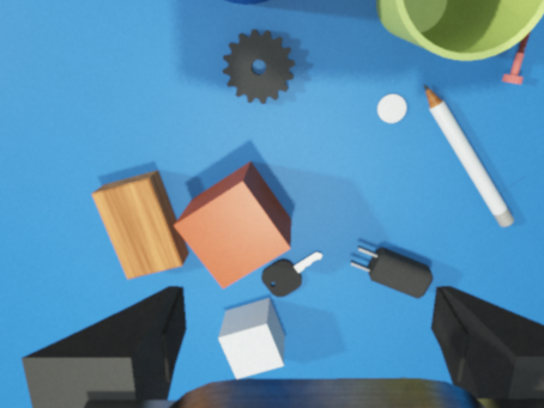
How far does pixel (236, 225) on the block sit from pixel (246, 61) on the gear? 0.108 meters
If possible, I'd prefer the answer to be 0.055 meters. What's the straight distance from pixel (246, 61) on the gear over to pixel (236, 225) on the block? 0.108 meters
